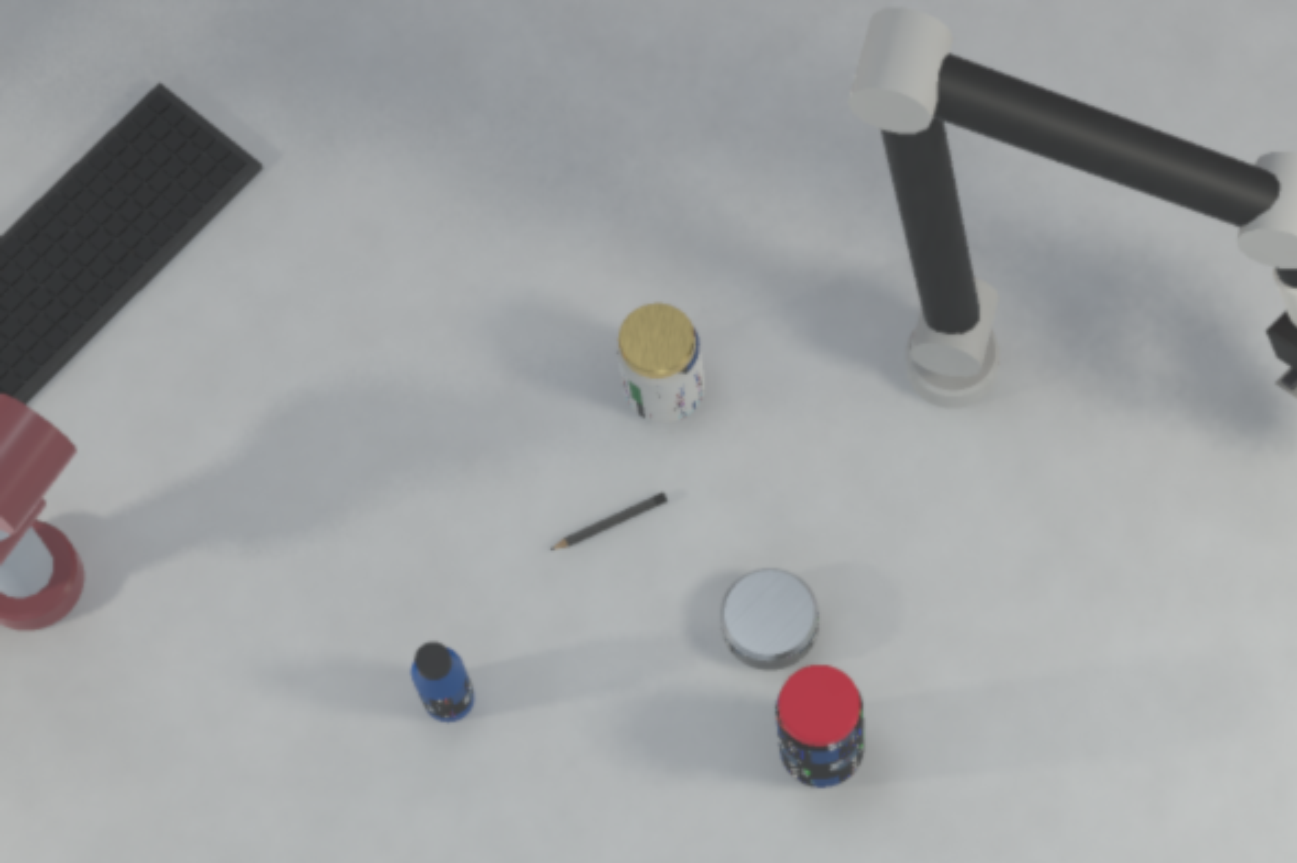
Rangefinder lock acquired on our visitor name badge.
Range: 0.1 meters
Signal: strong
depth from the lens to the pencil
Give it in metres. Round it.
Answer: around 2.8 meters
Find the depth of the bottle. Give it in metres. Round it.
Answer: around 2.6 meters
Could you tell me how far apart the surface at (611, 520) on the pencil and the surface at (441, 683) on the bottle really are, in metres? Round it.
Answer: around 0.2 meters
